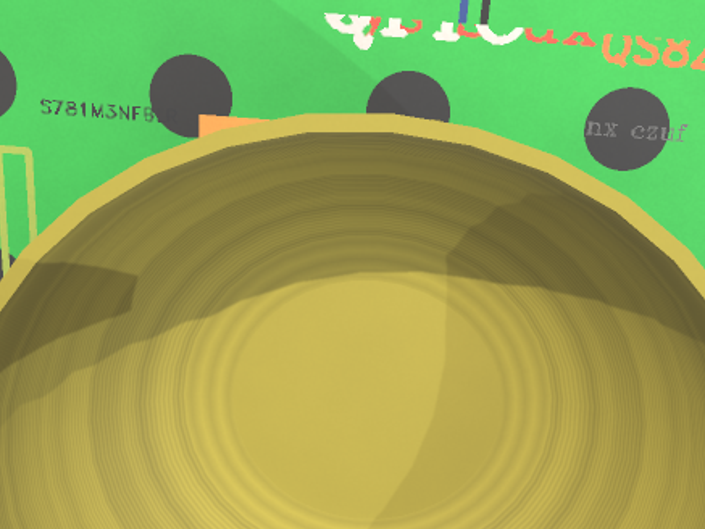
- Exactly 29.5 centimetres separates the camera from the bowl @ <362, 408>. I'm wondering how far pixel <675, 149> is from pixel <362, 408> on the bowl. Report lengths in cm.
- 12.4 cm
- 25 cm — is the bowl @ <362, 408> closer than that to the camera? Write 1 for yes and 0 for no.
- 0
